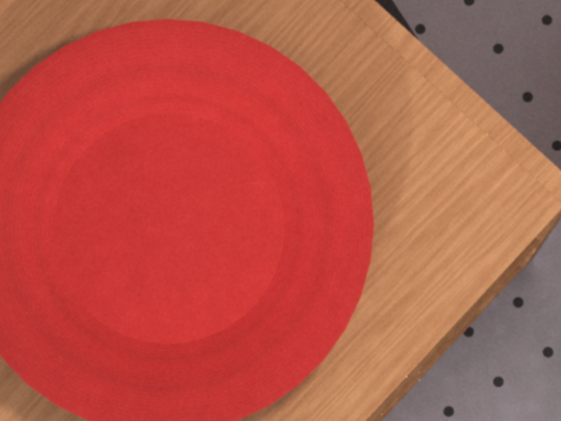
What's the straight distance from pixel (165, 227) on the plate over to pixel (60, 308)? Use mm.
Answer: 54
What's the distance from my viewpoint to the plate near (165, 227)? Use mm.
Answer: 910
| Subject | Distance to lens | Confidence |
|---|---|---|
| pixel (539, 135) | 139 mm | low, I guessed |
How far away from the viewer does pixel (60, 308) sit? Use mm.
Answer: 905
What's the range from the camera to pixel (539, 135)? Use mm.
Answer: 1235
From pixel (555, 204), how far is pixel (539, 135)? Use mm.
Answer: 333
